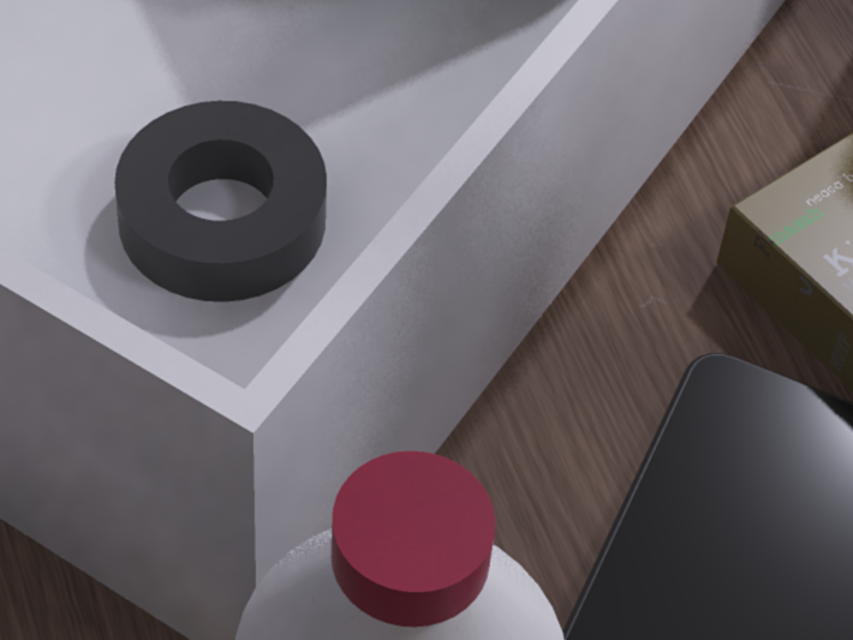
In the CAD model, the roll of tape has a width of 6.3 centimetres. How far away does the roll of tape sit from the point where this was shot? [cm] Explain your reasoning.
Actual size ~ 6.3 cm, as given
Opposite edges: (117, 201), (326, 201)
Size in the image = 326 - 117 = 209 px
Focal length ~ 2170 px
Depth = focal length * actual size / size in the image = 2170 * 6.3 / 209 = 65.4 cm
